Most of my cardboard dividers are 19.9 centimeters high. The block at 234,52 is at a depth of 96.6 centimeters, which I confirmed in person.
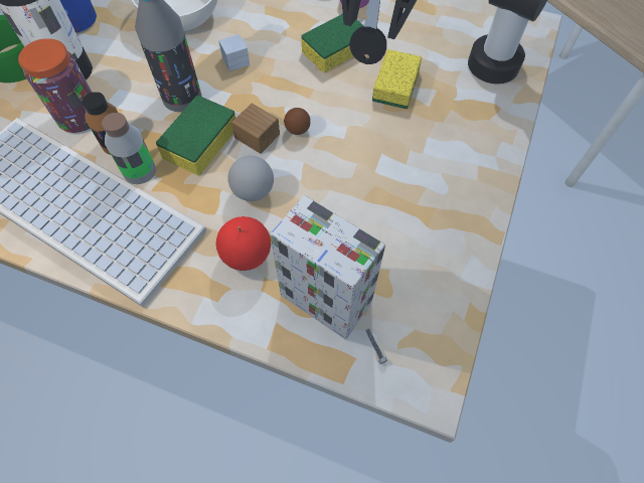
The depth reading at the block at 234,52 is 96.6 centimeters.
